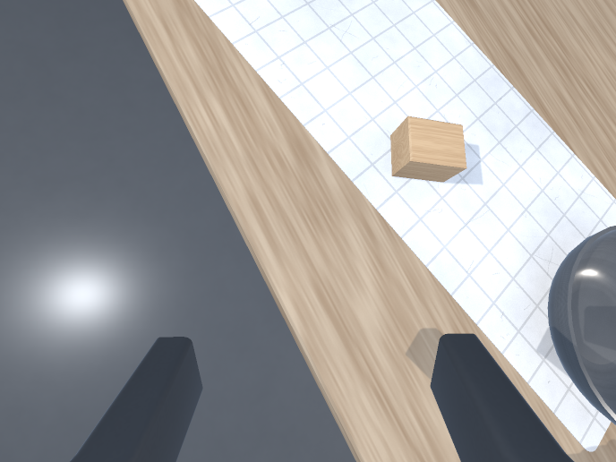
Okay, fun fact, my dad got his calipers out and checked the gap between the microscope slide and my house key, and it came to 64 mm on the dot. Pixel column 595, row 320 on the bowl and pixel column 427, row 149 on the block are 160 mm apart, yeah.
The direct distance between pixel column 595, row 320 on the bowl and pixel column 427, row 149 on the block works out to 160 mm.
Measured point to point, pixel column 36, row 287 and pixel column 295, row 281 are 612 mm apart.
